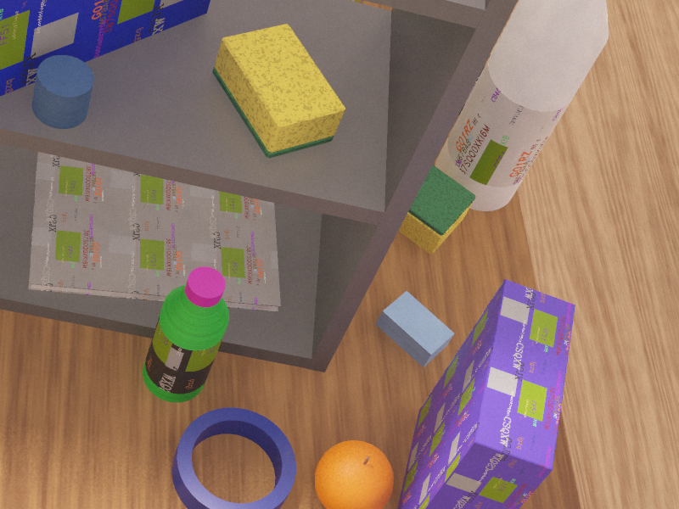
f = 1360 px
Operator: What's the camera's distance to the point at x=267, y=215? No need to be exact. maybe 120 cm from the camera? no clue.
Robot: 127 cm
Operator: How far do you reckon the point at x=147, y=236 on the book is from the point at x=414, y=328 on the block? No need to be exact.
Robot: 26 cm
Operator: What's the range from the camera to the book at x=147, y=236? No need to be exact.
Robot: 122 cm
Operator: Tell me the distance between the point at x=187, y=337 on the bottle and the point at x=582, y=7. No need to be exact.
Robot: 45 cm
